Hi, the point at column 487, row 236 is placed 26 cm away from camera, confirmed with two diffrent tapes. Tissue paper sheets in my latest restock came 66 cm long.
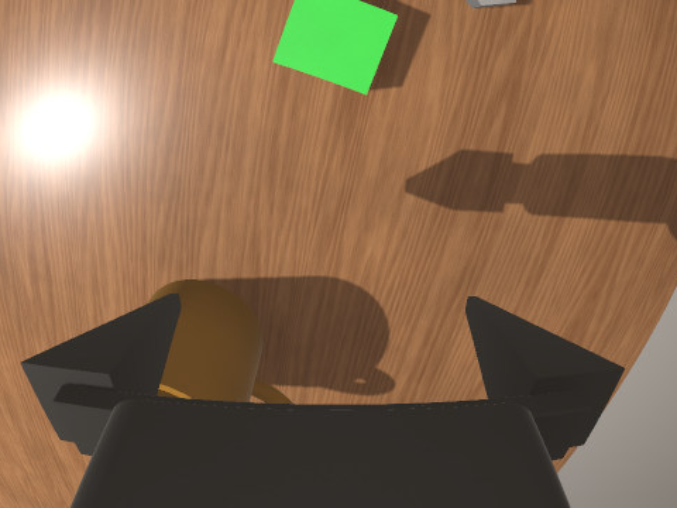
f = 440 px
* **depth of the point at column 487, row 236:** 26 cm
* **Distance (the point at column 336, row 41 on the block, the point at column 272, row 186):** 9 cm
